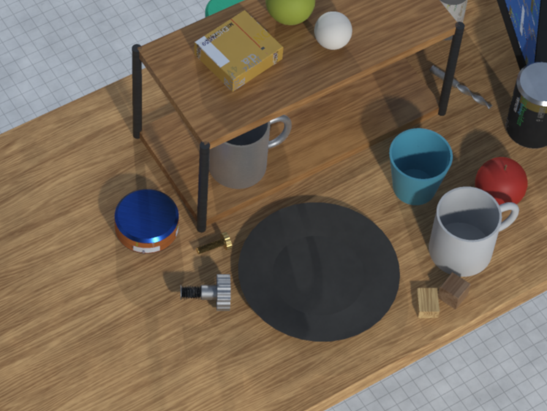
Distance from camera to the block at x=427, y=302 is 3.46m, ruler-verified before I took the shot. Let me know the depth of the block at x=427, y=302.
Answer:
Depth: 3.46m.
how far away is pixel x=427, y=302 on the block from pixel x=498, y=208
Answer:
I get 0.2m.
